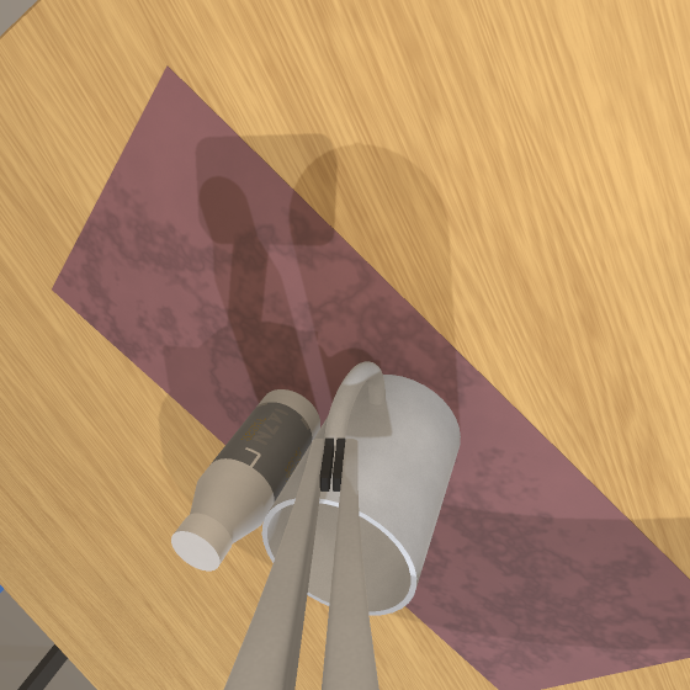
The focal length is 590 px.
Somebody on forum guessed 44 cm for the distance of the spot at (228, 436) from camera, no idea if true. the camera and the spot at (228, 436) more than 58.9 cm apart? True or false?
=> false
